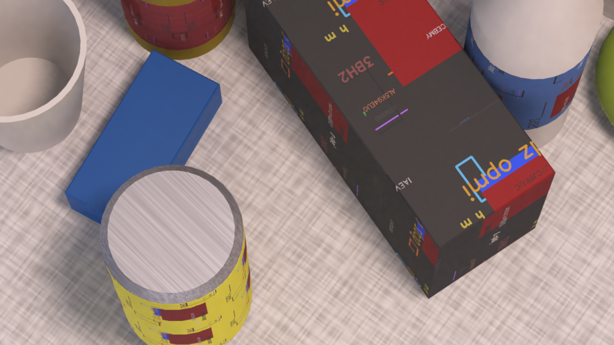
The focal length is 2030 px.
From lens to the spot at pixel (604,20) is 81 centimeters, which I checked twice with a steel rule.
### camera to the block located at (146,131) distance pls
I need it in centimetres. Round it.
77 centimeters.

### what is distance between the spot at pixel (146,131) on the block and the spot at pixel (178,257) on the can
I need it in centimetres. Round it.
10 centimeters.

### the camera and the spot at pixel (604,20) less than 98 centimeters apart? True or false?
True.

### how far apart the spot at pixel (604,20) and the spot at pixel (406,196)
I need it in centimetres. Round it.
15 centimeters.

